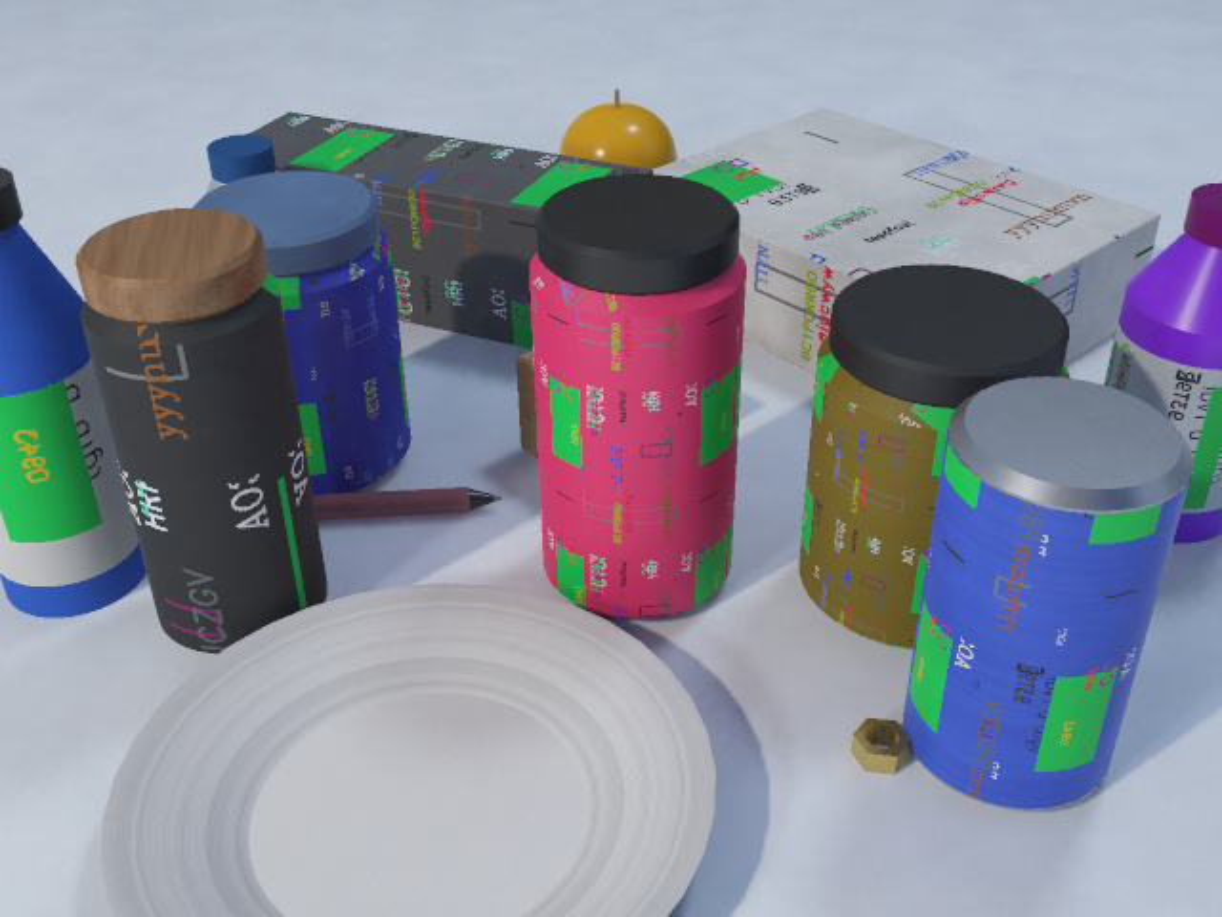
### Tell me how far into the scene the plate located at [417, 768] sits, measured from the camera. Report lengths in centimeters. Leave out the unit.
42.9

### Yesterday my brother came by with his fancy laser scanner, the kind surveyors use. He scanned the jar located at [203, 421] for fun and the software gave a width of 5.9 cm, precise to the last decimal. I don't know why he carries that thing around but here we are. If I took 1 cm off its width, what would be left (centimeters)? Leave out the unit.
4.9

